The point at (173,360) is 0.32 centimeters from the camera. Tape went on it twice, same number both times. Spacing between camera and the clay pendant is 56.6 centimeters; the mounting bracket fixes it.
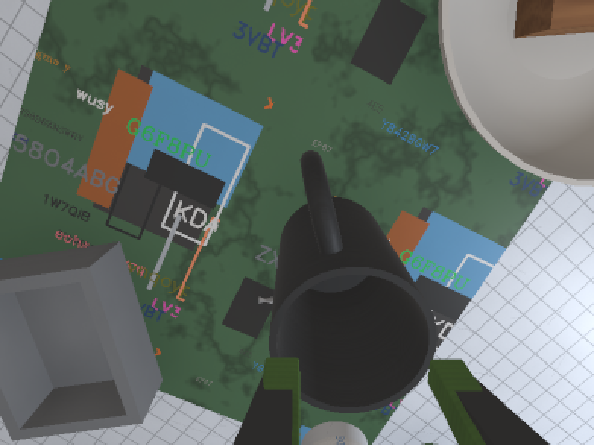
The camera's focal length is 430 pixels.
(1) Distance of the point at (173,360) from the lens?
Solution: About 29.5 centimeters, going by the photo. Is 0.32 centimeters a typo?
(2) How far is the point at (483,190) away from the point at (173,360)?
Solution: 23.2 centimeters
